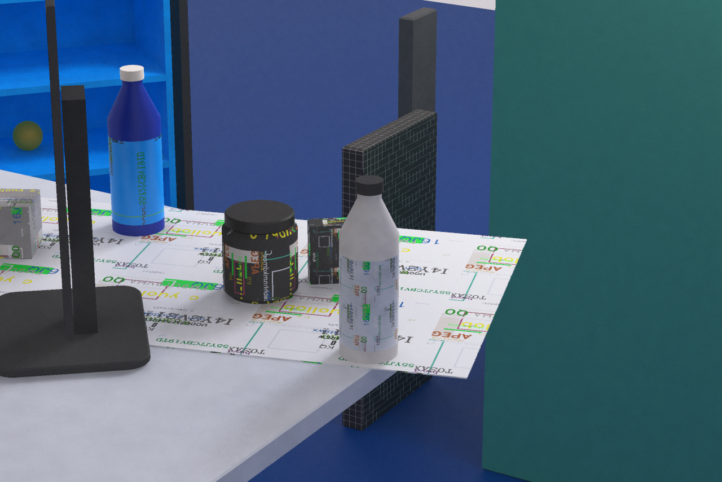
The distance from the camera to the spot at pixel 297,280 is 2.18 m.
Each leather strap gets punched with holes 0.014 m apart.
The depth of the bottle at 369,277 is 1.97 m.
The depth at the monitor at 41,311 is 2.11 m.
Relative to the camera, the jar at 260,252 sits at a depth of 2.13 m.
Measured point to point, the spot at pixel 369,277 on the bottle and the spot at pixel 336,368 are 0.11 m apart.
